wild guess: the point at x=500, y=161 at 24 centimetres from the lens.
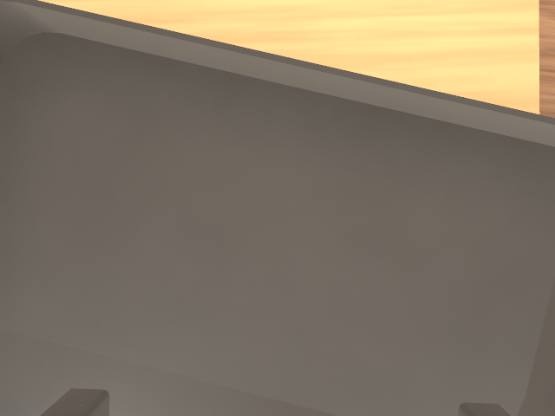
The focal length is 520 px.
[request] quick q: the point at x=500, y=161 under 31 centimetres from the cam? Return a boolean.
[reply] True
